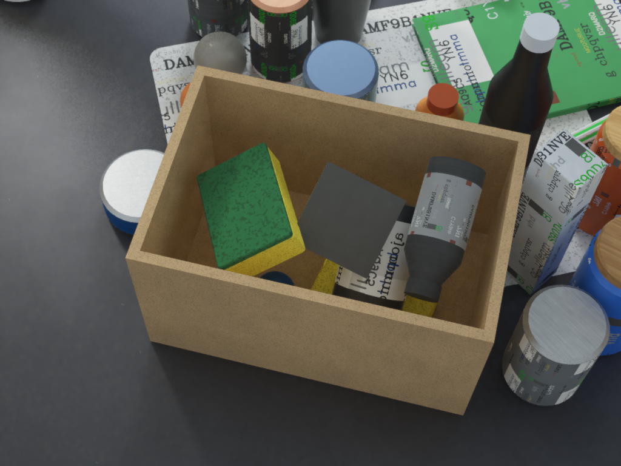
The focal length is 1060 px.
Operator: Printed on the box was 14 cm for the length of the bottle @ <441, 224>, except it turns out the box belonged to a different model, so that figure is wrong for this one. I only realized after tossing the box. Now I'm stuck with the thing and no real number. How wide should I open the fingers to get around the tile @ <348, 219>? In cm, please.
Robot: 7.5 cm
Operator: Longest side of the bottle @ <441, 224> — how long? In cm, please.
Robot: 12.2 cm
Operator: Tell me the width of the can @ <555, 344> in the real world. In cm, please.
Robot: 7.2 cm
